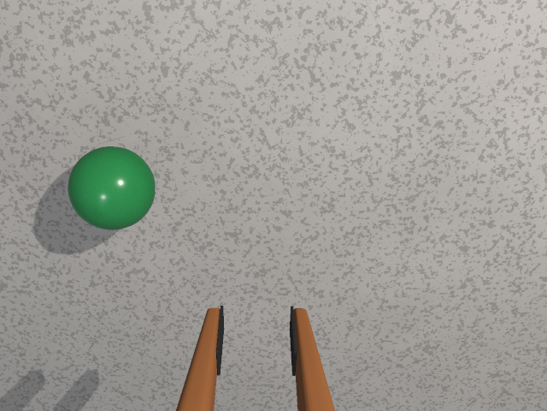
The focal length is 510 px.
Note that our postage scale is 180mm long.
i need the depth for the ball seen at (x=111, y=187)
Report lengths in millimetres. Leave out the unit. 224
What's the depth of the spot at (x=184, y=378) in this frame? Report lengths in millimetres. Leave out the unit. 344
